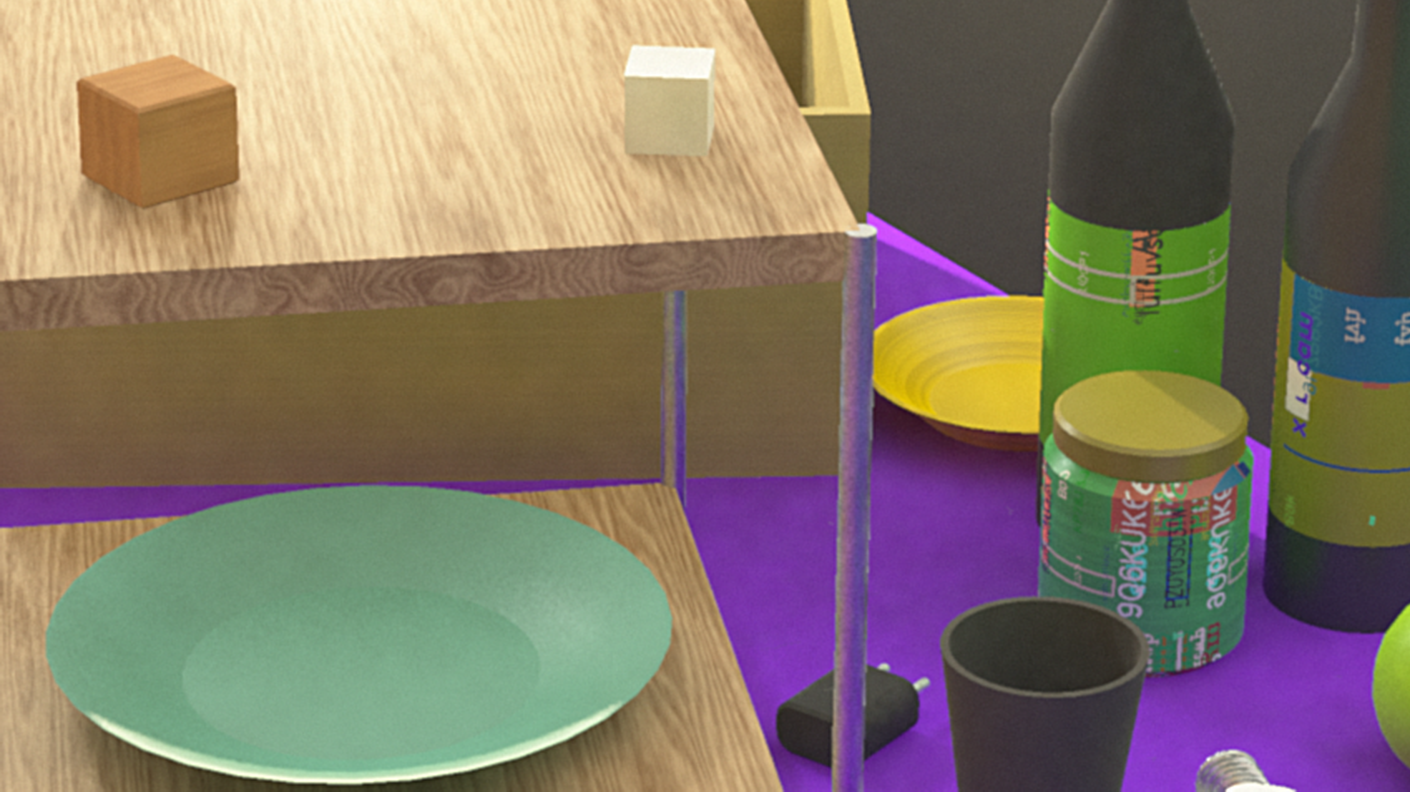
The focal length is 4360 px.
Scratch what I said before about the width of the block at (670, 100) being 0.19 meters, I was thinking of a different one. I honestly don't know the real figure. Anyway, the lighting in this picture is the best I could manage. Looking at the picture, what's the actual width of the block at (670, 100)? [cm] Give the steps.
Depth ≈ 146.1 cm
Opposite edges: (625, 101), (713, 101)
Apparent size = 713 − 625 = 88 px
Actual size = depth × apparent size / focal length = 146.1 × 88 / 4360 = 2.9 cm
